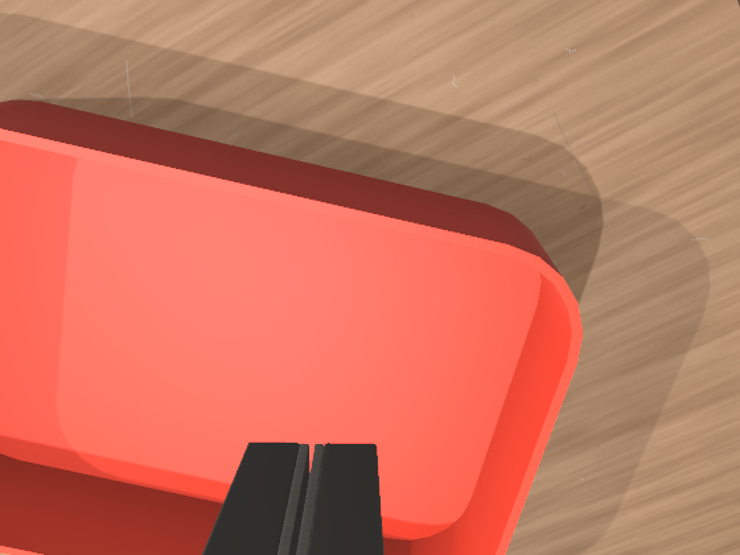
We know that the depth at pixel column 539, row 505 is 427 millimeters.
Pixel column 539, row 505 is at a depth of 427 millimeters.
